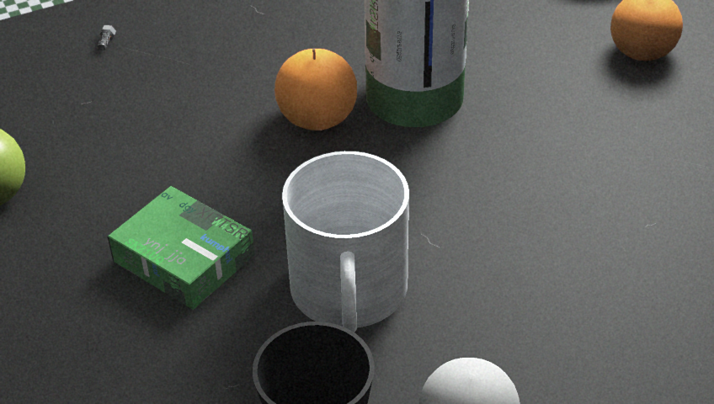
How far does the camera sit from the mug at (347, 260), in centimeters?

82.6cm

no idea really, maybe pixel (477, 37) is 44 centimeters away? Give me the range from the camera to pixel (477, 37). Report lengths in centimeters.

115.1cm

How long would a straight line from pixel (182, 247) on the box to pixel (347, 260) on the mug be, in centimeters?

15.4cm

